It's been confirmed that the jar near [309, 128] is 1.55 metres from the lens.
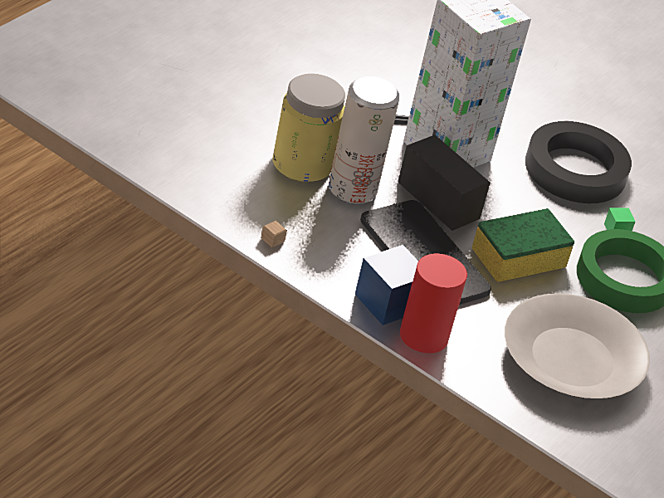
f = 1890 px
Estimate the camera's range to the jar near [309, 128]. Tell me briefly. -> You said it's 1.55 metres.
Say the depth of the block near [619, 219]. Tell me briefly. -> That's 1.6 metres.
